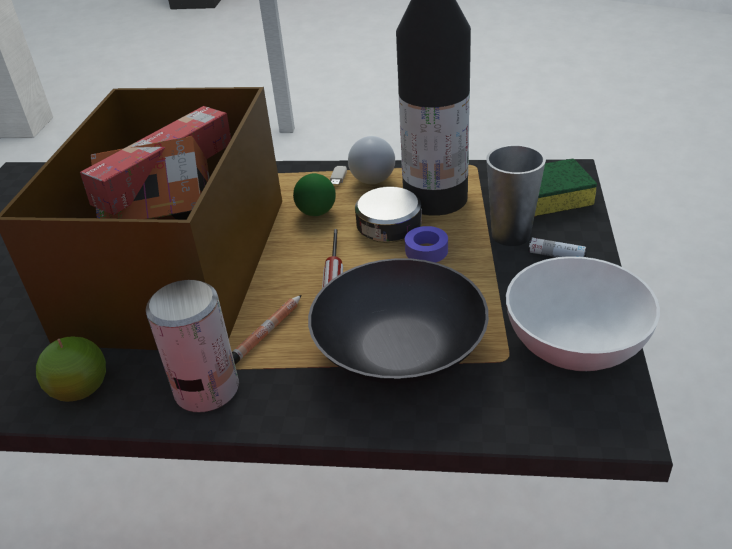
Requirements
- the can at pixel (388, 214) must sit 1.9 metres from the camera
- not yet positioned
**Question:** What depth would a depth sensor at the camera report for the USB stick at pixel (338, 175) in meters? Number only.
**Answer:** 1.065

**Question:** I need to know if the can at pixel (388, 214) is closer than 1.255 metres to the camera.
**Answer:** Yes

